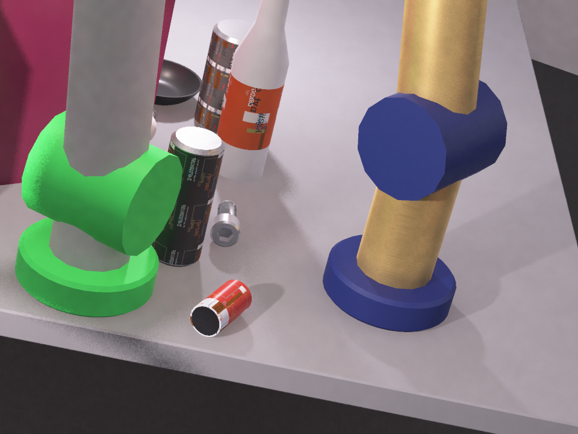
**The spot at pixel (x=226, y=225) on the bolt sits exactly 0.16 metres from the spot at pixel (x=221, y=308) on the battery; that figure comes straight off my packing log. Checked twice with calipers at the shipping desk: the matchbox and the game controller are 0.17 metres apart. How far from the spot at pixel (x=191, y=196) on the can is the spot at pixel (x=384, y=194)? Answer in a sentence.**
I get 0.19 metres.

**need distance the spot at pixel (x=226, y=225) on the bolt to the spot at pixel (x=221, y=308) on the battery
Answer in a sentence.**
It comes to 0.16 metres.

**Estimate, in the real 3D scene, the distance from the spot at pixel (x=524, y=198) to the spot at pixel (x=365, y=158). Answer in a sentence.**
I get 0.42 metres.

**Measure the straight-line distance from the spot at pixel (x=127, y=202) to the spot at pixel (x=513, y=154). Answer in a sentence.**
It comes to 0.71 metres.

